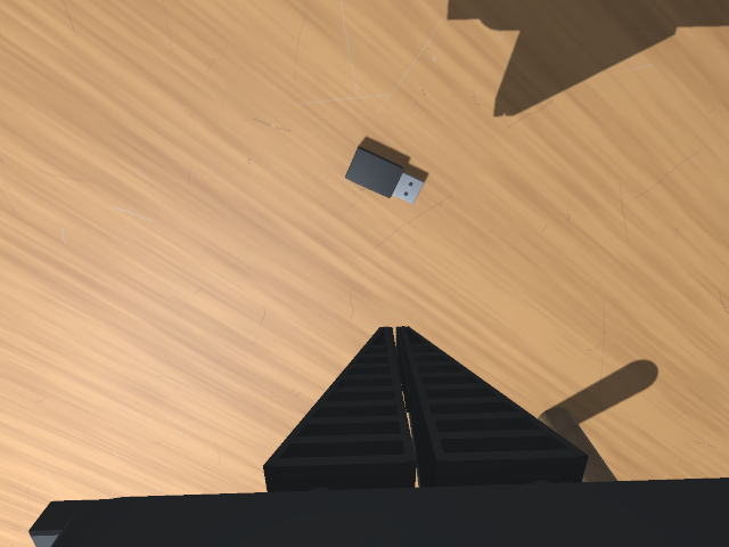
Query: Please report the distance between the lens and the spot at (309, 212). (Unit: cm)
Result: 21cm.
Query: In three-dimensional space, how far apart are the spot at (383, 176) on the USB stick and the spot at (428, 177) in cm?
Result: 2.5cm.
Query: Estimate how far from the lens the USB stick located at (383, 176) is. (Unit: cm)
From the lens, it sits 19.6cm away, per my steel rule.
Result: 19.6cm.
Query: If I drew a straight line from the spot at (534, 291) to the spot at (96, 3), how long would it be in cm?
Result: 25.2cm.
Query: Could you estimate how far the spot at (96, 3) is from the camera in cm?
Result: 17.3cm.
